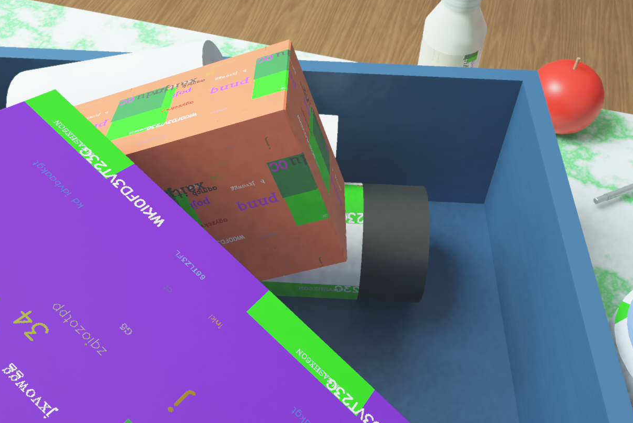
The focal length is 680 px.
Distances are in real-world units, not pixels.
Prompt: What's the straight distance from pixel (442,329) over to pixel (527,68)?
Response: 137.3cm

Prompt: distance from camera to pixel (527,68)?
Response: 167.8cm

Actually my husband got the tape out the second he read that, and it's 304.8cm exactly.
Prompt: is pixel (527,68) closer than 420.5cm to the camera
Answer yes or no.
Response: Yes

